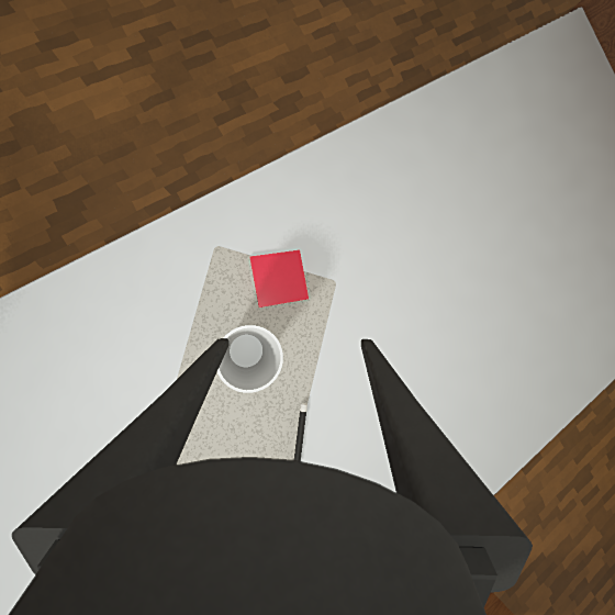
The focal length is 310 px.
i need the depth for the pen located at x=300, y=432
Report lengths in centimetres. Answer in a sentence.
In camera coordinates, the pen located at x=300, y=432 has a depth of 48.1 cm.
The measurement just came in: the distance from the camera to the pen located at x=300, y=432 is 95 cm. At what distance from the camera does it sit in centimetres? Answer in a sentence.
Measured from the camera, the pen located at x=300, y=432 is 95 cm away.
